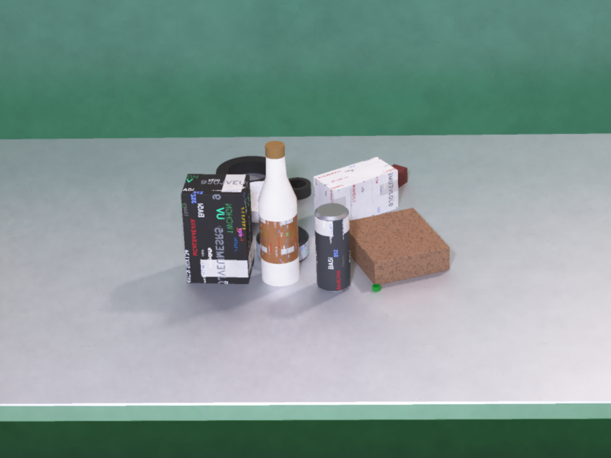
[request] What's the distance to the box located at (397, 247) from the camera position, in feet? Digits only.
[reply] 10.1
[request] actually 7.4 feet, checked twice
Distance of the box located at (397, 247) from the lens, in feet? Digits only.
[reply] 7.4
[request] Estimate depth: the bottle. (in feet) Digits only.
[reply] 7.2
